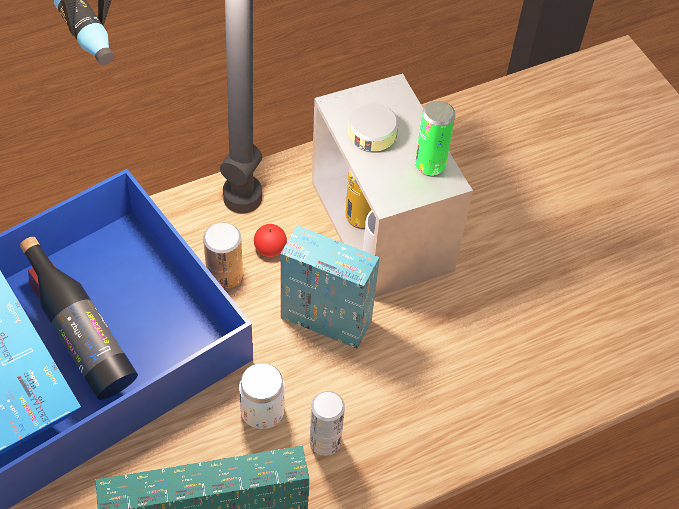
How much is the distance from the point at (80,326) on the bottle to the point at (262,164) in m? 0.54
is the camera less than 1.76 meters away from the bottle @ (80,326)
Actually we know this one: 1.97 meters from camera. no
